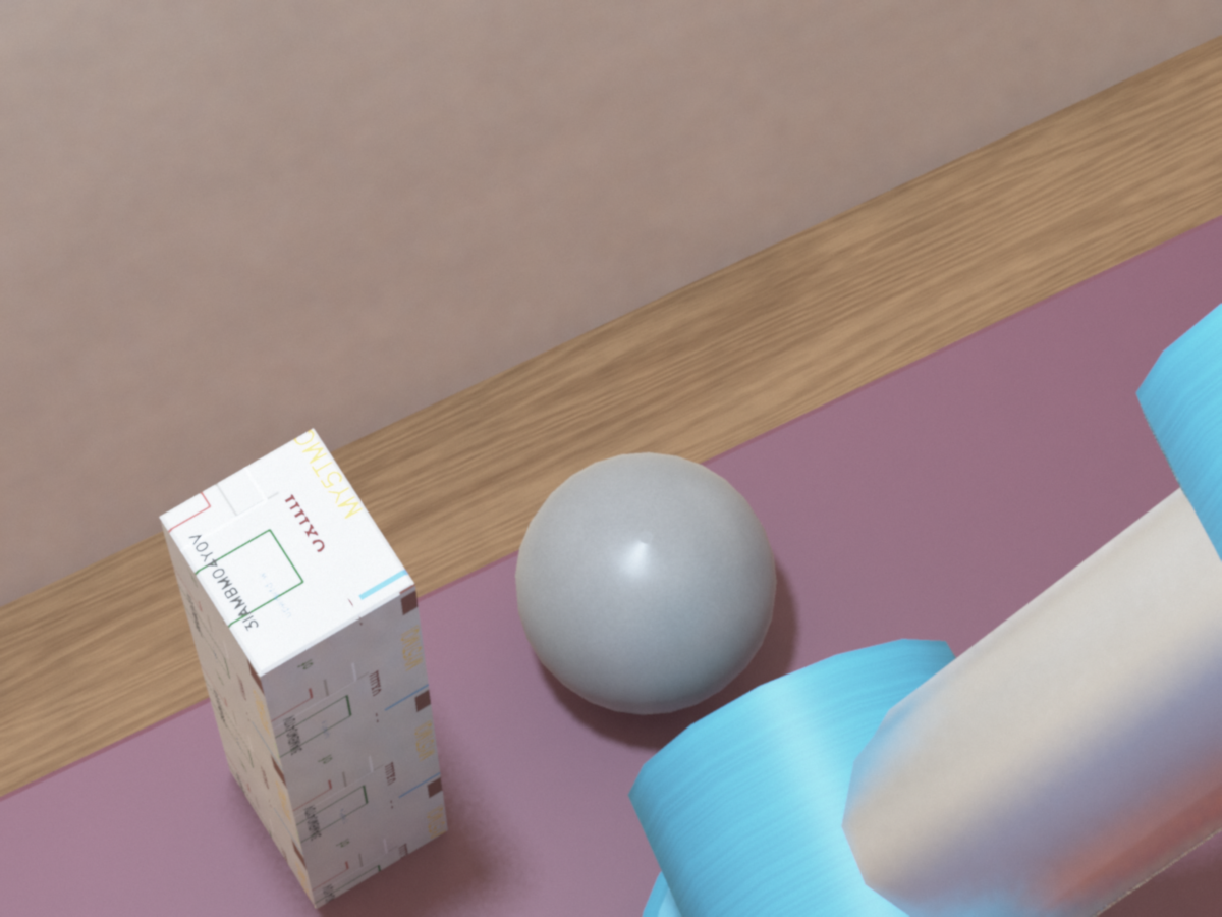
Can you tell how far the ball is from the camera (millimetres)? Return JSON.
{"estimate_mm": 1095}
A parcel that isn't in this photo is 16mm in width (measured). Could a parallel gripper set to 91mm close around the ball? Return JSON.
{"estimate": true}
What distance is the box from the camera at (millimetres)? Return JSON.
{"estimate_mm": 973}
